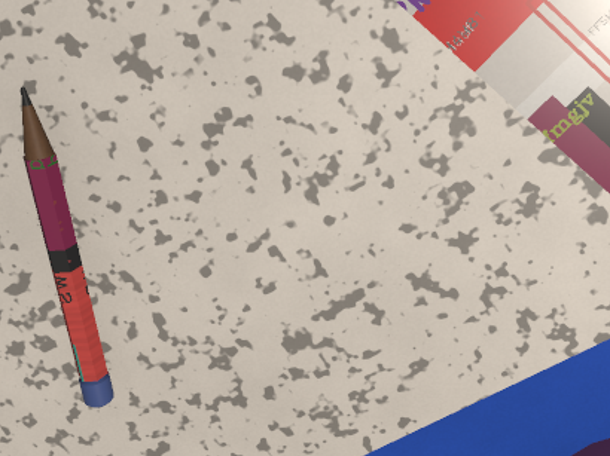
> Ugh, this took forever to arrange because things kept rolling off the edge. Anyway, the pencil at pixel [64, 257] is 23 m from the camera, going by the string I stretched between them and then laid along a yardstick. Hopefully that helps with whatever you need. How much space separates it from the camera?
I think there's been a mix-up: it looks like 23.3 centimetres, not 23 m.
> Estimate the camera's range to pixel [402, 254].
23.6 centimetres
